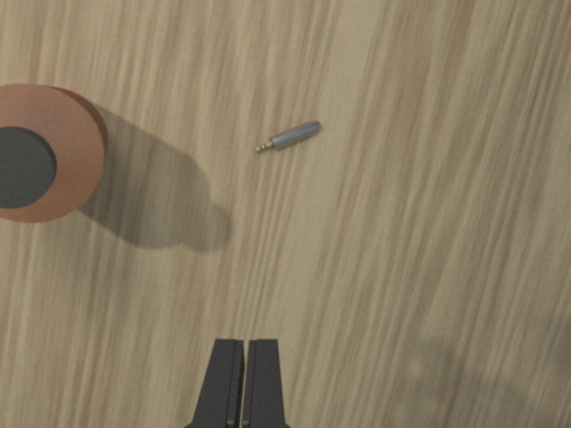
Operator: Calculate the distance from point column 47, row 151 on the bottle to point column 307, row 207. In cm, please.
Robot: Approximately 22.6 centimetres
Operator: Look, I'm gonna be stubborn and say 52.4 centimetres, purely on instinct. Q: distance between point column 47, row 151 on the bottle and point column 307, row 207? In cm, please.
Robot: Approximately 22.6 centimetres
